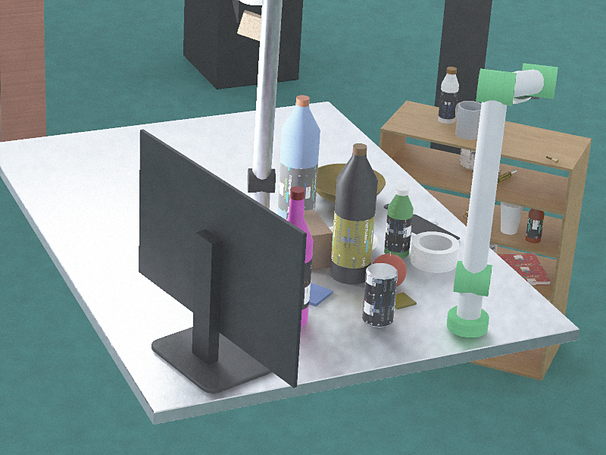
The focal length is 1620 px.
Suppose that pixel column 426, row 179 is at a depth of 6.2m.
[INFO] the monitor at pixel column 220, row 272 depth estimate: 3.99m
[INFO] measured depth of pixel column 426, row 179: 6.2m
